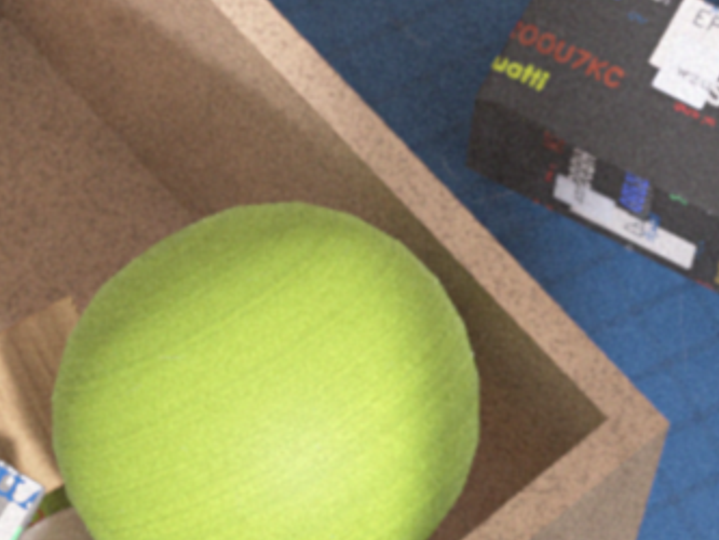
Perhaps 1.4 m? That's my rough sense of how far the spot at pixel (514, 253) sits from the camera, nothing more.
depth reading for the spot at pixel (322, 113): 0.895 m
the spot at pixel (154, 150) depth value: 1.003 m
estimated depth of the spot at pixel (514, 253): 1.016 m
